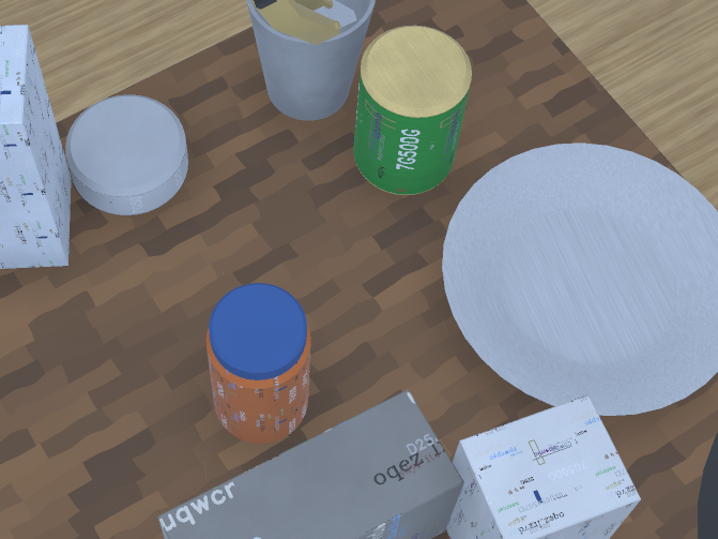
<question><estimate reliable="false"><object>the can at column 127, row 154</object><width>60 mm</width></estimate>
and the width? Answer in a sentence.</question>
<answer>The width of the can at column 127, row 154 is 83 mm.</answer>
